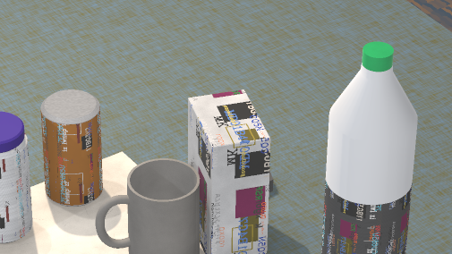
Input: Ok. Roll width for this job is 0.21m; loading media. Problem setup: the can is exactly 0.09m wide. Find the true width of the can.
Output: That's given as 0.09m.
